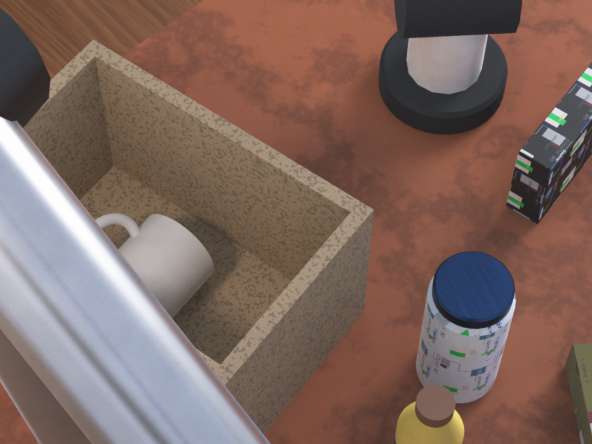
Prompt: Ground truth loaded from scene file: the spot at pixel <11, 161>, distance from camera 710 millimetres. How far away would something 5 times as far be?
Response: 3550 millimetres

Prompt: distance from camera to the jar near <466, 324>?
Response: 1173 millimetres

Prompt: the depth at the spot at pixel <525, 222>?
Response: 1394 millimetres

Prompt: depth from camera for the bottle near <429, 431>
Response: 1127 millimetres

